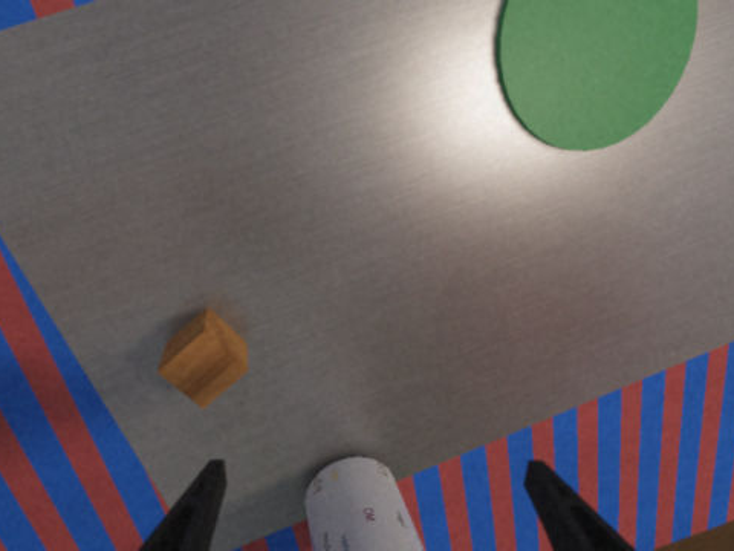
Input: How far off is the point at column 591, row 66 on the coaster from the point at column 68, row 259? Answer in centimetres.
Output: It comes to 25.2 cm.
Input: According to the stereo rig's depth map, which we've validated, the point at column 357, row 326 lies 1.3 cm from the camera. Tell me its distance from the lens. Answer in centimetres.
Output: I think there's been a mix-up: it looks like 24 cm, not 1.3 cm.
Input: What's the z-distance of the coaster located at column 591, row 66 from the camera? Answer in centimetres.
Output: I'd estimate 22.3 cm.
